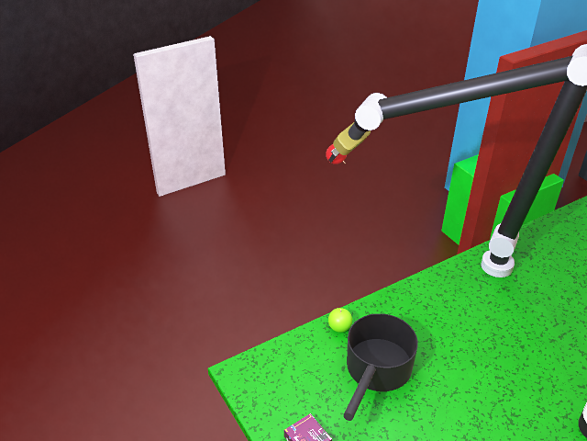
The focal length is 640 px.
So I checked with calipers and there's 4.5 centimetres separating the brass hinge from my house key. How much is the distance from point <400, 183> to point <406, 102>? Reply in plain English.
About 202 centimetres, straight-line.

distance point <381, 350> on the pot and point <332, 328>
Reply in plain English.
Roughly 14 centimetres.

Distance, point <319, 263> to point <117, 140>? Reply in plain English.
Estimated: 164 centimetres.

